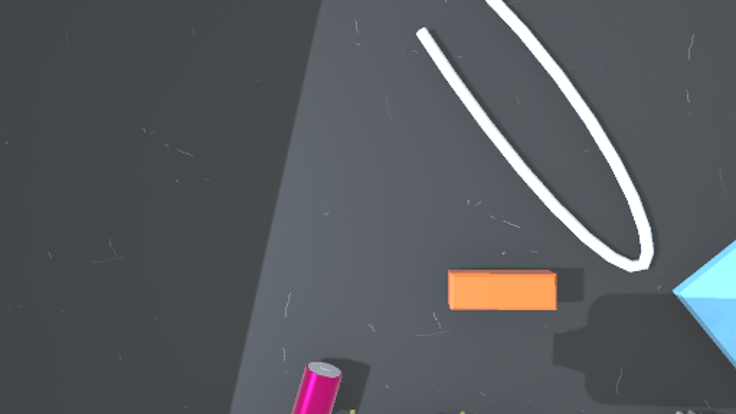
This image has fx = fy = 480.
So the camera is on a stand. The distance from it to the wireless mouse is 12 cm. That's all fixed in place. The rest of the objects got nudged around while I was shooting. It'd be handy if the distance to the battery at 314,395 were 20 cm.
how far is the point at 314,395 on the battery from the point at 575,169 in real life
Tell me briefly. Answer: Around 16.8 cm, point to point.
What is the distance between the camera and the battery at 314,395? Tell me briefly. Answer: Roughly 22.8 cm from the viewpoint.
